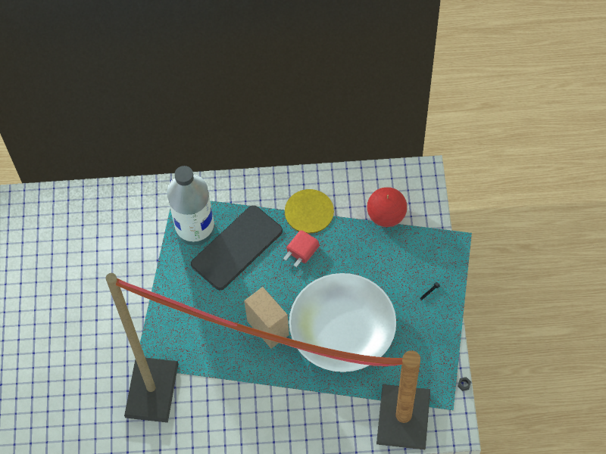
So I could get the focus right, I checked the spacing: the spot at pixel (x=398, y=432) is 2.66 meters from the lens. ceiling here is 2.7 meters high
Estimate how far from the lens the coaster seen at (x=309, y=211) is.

2.92 meters.

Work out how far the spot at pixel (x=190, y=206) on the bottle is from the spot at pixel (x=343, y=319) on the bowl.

0.41 meters.

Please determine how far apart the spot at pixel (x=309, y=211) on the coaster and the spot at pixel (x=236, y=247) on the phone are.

0.19 meters.

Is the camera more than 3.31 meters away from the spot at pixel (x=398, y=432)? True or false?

False.

